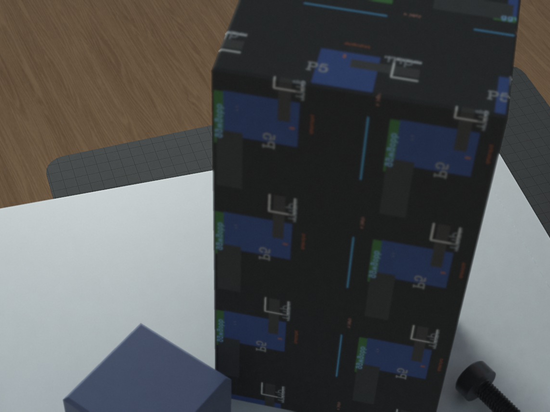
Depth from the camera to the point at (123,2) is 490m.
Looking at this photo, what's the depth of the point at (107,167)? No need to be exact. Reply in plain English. About 0.79m from the camera.
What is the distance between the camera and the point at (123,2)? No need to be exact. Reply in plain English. About 2.36m, going by the photo. Is 490m a typo?
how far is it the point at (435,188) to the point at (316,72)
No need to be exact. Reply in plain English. About 0.05m apart.
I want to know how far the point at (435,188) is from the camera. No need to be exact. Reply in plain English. I'd estimate 0.33m.
